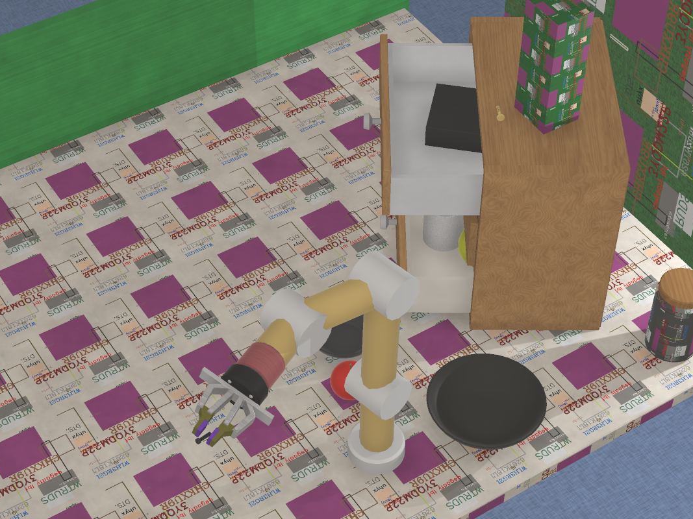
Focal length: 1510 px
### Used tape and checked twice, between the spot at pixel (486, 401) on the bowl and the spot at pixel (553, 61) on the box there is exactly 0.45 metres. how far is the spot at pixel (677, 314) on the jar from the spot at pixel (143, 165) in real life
Roughly 0.82 metres.

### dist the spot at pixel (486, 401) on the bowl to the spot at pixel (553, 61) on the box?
0.45 metres.

